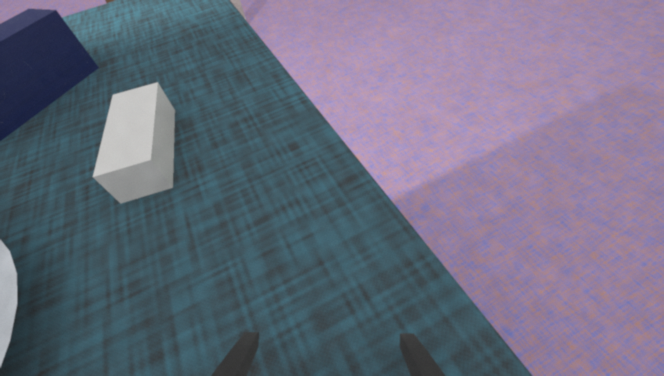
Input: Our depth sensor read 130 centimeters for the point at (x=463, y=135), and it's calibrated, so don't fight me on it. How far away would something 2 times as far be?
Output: Going by the figure you gave, it's 260 centimeters.
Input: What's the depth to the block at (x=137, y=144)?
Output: 24 centimeters.
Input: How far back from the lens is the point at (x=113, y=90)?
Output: That's 35 centimeters.
